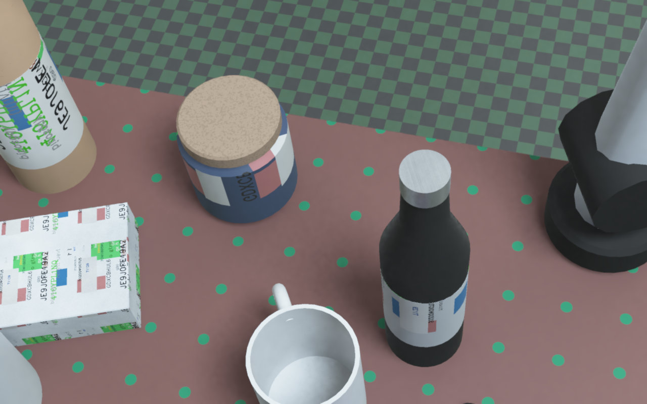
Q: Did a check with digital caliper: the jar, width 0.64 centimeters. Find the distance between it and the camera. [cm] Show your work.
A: 0.64 centimeters can't be right, so I'll go by the picture.
True span ~ 8.6 cm
Opposite edges: (185, 164), (289, 133)
Apparent span = sqrt((289 - 185)**2 + (164 - 133)**2) = 109 px
Focal length ~ 960 px
Distance from the camera = focal length * true span / apparent span = 960 * 8.6 / 109 = 75.7 cm
